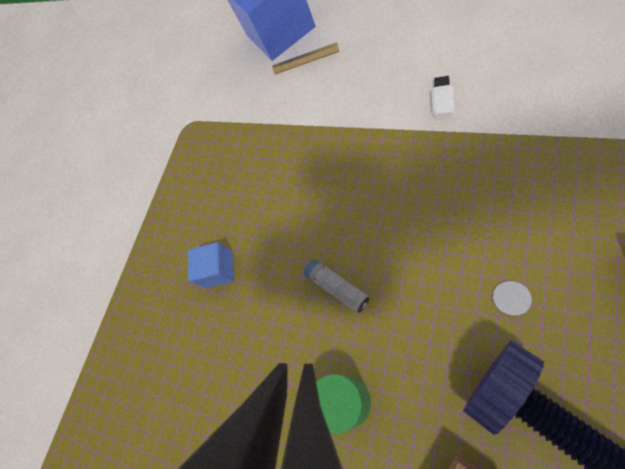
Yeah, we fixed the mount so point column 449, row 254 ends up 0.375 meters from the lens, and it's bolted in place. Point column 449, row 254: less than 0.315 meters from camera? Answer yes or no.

no

